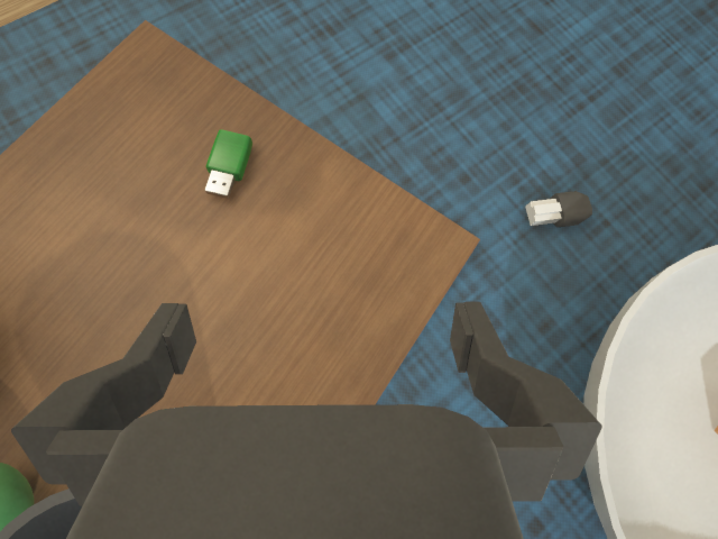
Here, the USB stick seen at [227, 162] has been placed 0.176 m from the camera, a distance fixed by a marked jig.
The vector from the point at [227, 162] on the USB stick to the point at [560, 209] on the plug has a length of 0.135 m.
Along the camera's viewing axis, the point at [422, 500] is 0.053 m out.
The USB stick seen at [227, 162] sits 0.176 m from the camera.
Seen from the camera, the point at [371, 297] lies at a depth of 0.174 m.
